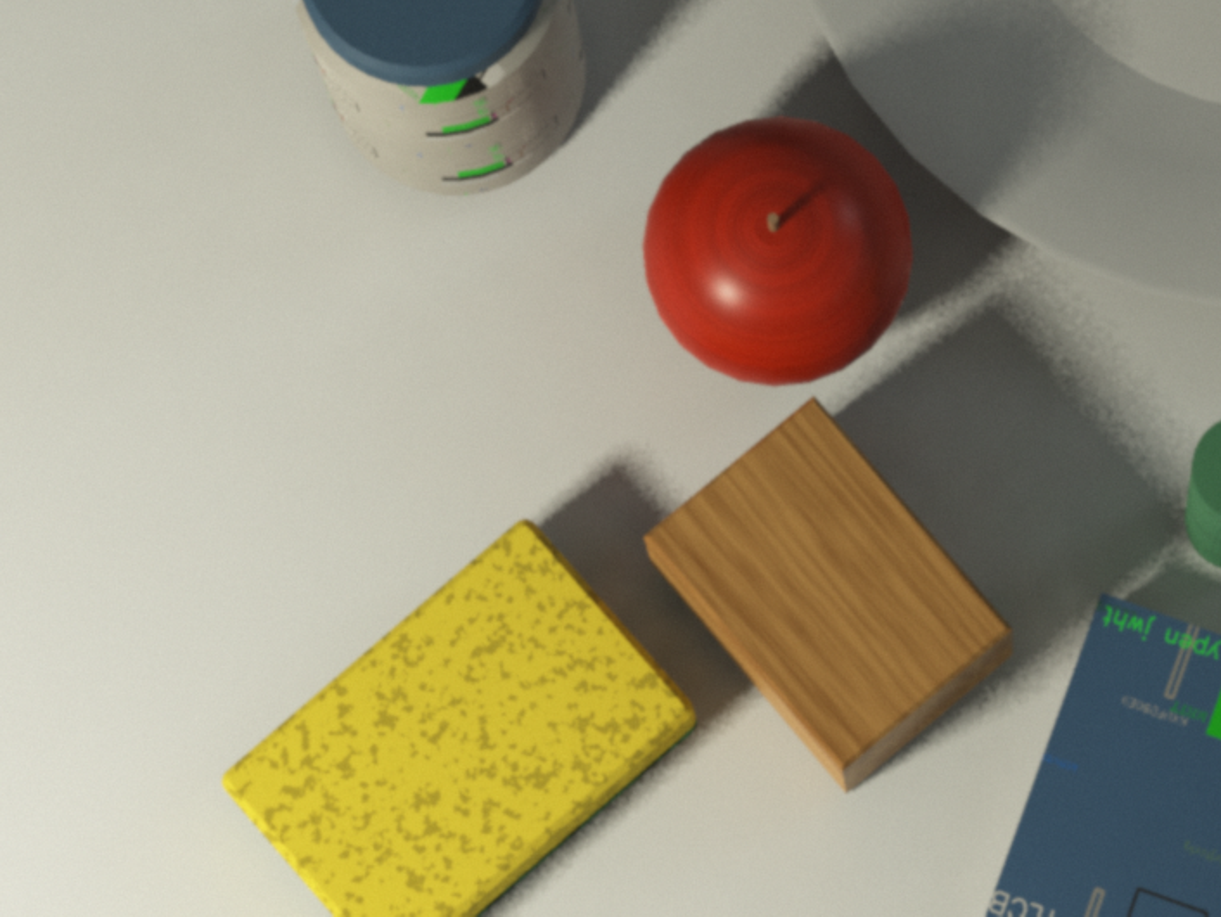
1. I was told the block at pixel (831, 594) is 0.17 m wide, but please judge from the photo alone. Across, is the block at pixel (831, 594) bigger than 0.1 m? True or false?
false
